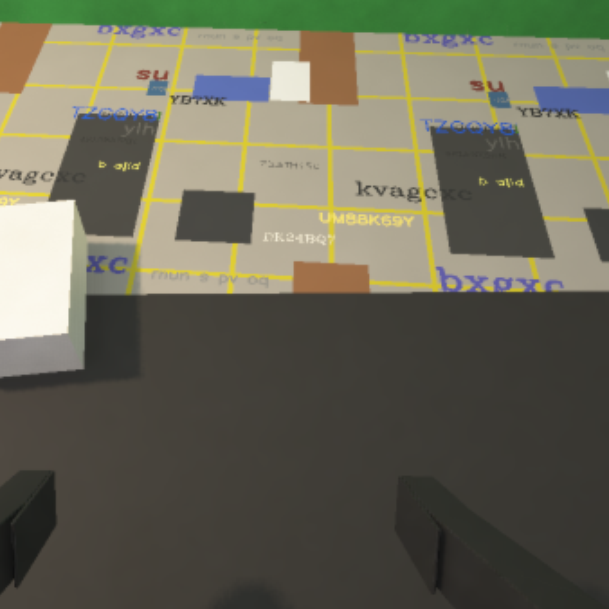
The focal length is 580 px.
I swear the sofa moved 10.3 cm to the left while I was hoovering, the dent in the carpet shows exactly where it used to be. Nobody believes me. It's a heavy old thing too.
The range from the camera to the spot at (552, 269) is 28.7 cm.
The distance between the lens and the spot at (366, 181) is 31.3 cm.
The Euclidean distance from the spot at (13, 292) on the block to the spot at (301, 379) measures 12.1 cm.
